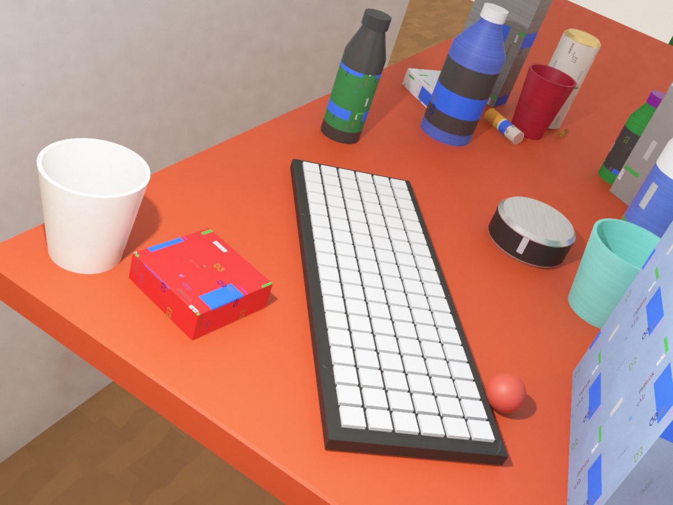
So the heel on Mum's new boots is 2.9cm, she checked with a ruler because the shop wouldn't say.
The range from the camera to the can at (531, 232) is 73.6cm.
